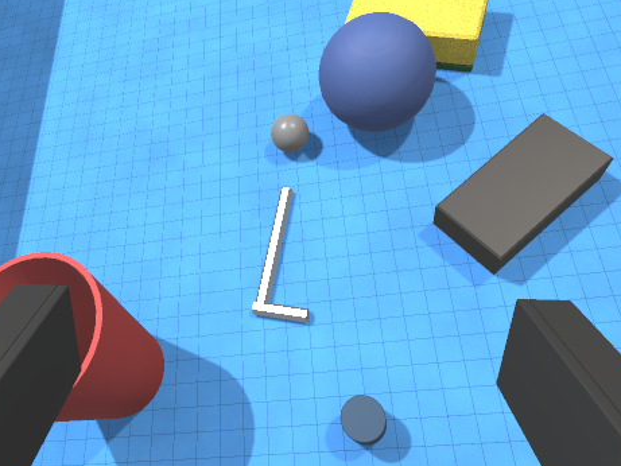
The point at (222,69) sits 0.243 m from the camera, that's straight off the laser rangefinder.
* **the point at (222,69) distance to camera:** 0.243 m
